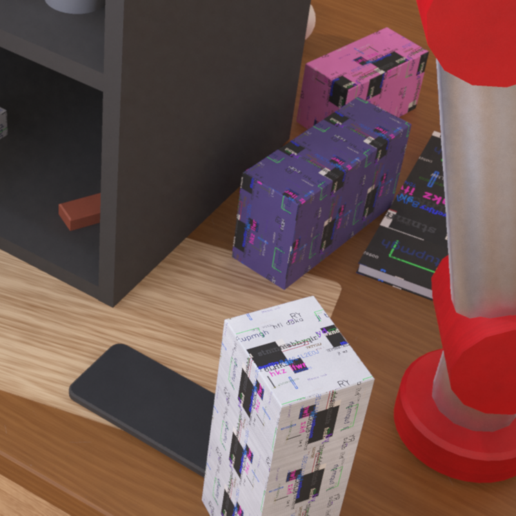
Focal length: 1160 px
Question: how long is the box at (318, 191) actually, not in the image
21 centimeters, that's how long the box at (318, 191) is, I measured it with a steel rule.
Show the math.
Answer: True span ≈ 21.0 cm (given)
No estimate is needed, so the answer is 21.0 cm.
